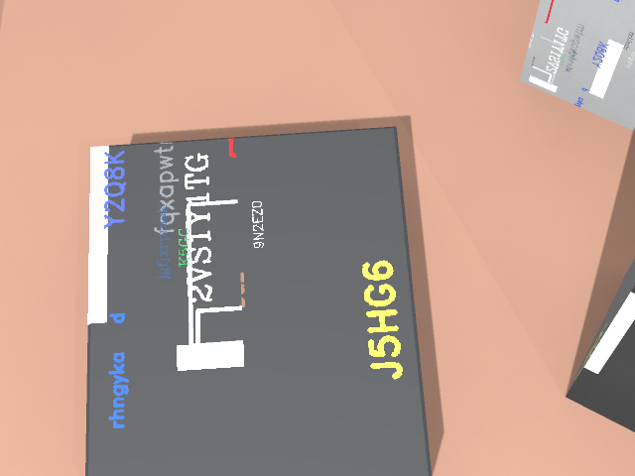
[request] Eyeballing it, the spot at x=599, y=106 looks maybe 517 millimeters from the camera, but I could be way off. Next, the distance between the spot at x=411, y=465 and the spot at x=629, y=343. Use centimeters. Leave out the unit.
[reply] 5.1
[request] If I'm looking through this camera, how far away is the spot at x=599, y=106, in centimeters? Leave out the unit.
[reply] 30.5
